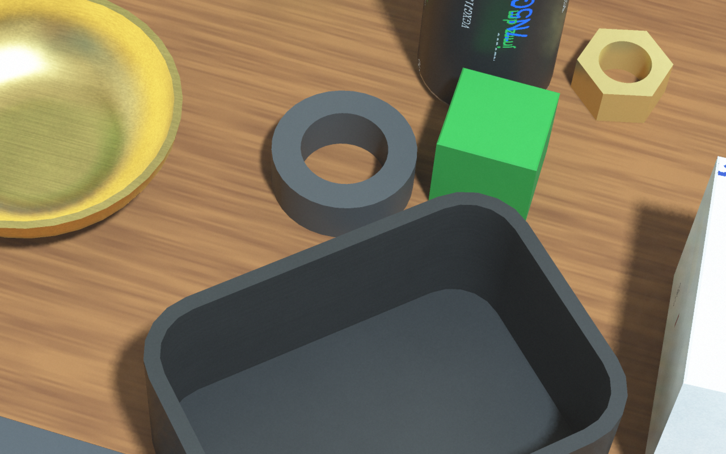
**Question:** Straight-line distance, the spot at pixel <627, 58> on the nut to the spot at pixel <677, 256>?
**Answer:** Approx. 8.8 cm

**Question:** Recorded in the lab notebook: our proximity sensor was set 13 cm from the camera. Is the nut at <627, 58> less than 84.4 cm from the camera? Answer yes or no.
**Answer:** Yes

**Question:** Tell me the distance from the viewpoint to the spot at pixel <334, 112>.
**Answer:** Approx. 65.3 cm

